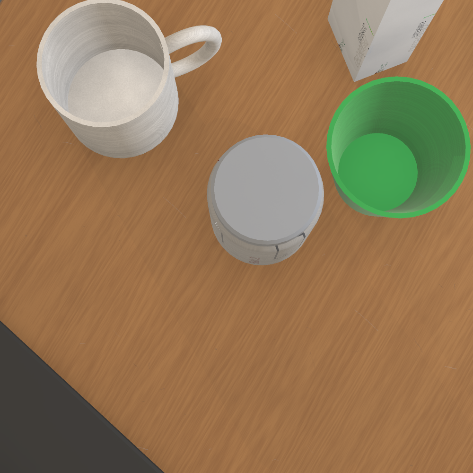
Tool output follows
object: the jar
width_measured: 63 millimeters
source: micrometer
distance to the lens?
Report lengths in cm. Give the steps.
Real span = 6.3 cm, as given
Opposite edges: (214, 166), (311, 230)
Apparent span = √((311 − 214)² + (230 − 166)²) = 116 px
Focal length ≈ 960 px
Depth = focal length × real span ÷ apparent span = 960 × 6.3 ÷ 116 = 52.1 cm
